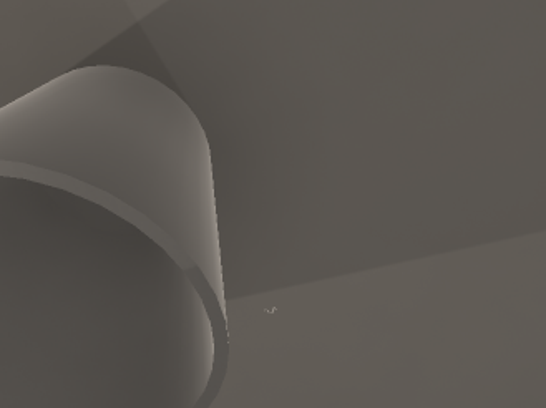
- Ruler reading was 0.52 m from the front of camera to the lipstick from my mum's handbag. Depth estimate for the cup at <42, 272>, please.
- approximately 0.172 m
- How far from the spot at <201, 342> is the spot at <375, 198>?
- approximately 0.08 m
